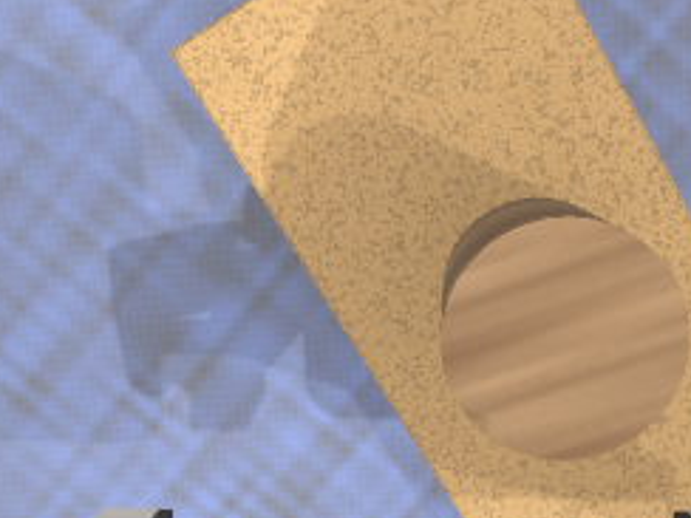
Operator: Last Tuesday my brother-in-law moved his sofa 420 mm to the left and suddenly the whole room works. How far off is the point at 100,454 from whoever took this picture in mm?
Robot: 180 mm
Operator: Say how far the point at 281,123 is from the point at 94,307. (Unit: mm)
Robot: 56 mm
